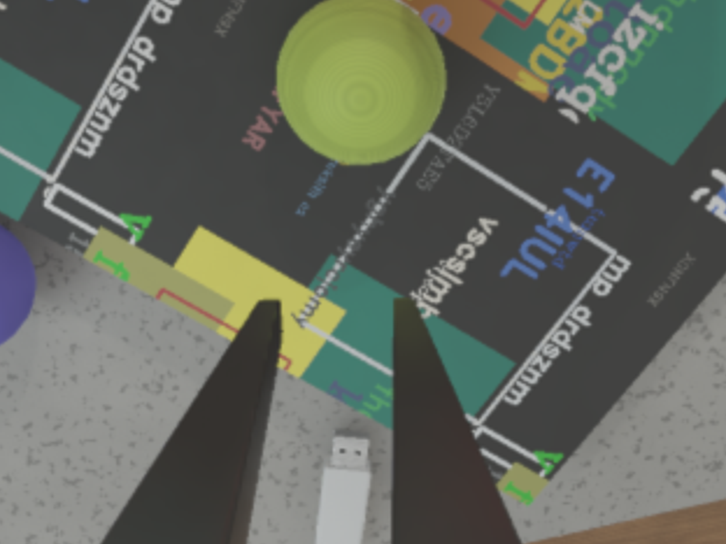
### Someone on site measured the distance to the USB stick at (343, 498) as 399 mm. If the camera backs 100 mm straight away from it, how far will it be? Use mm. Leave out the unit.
499

